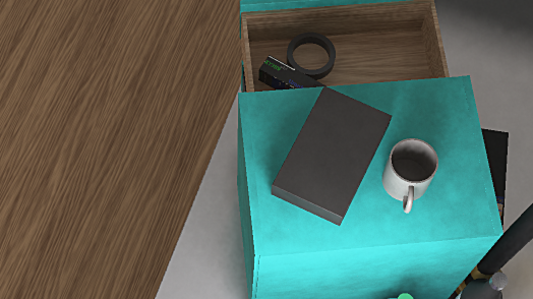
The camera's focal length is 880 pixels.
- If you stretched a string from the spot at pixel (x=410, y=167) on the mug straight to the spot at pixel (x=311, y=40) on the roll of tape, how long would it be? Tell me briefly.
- roughly 1.3 feet
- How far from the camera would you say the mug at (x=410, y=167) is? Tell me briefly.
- Roughly 5.1 feet from the viewpoint.
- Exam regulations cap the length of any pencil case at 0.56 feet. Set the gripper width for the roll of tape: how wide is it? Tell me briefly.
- About 0.3 feet across.
